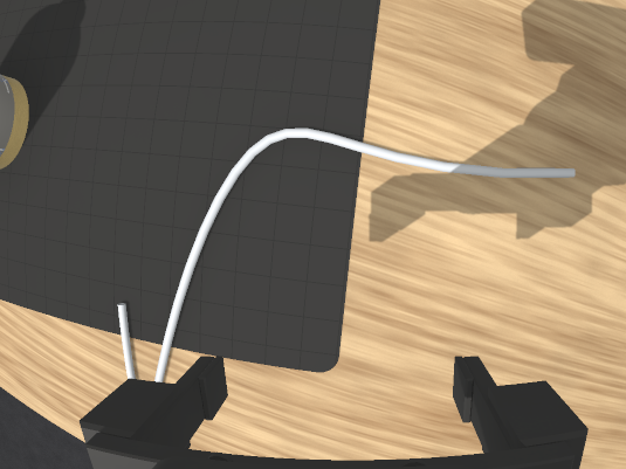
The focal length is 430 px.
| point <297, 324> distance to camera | 236 mm. |
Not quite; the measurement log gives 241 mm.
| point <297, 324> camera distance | 241 mm. |
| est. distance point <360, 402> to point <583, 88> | 230 mm. |
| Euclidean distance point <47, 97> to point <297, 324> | 228 mm. |
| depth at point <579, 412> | 225 mm. |
